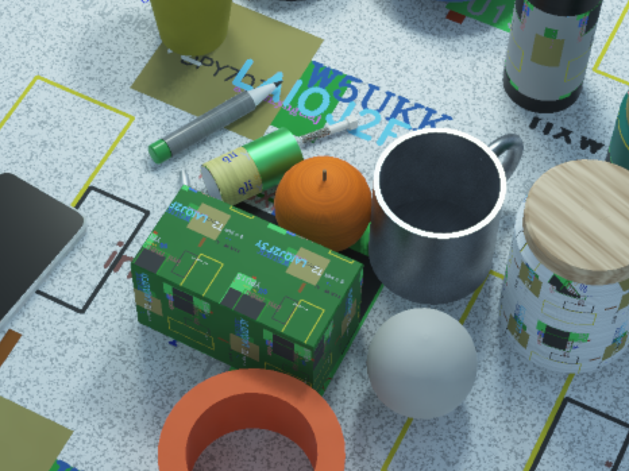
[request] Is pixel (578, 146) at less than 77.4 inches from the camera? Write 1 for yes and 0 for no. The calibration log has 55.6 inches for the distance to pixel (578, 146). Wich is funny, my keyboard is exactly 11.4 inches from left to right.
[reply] 1.
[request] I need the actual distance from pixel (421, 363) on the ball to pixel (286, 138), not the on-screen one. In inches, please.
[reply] Approx. 9.3 inches.
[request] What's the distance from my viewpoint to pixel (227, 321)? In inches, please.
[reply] Approx. 49.1 inches.
